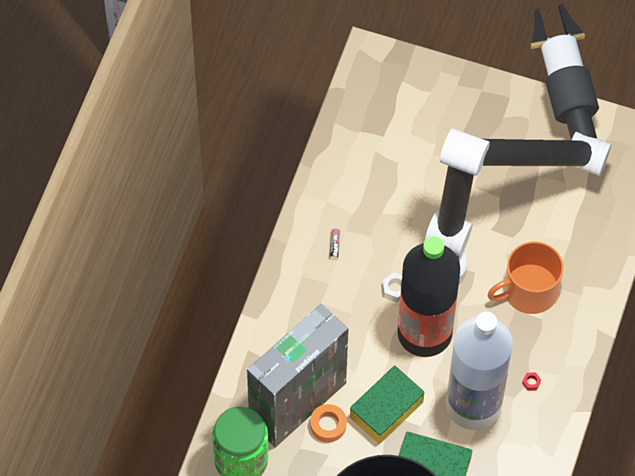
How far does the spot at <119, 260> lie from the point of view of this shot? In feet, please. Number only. 15.3
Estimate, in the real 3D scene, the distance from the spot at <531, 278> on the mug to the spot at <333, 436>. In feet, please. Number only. 1.4
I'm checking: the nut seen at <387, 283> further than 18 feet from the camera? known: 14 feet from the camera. No
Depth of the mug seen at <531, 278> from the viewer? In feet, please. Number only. 14.1
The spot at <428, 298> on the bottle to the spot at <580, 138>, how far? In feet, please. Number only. 1.4
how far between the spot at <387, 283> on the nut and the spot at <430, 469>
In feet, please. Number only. 1.1
